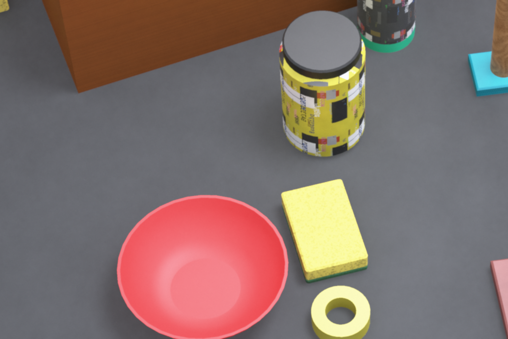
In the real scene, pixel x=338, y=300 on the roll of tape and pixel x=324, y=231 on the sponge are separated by 0.08 metres, point to point.
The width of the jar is 0.09 metres.
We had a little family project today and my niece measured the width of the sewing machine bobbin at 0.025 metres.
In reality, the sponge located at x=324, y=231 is 0.07 metres wide.
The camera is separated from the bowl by 1.89 metres.
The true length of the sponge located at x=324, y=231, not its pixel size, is 0.1 metres.
